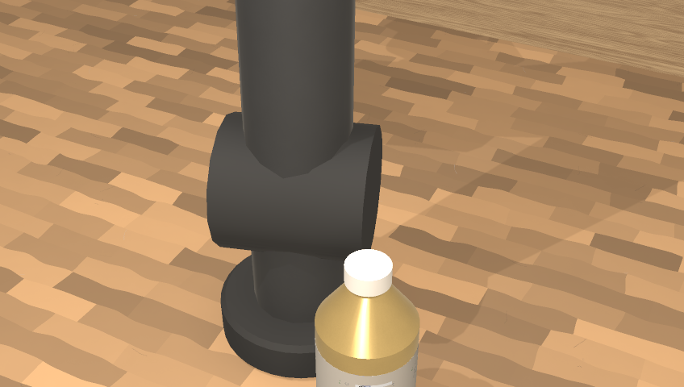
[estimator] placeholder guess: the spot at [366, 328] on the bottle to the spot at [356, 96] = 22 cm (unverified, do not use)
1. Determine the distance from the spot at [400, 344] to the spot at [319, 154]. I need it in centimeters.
13.7 cm
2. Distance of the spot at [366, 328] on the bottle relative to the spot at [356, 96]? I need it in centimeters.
51.4 cm
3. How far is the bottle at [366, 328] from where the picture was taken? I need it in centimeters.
54.6 cm
